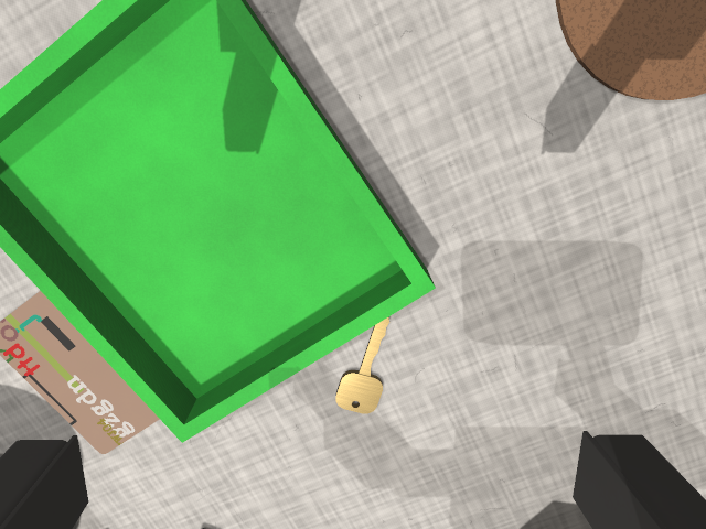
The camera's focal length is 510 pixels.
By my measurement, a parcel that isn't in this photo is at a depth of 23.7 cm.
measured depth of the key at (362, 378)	24.9 cm.
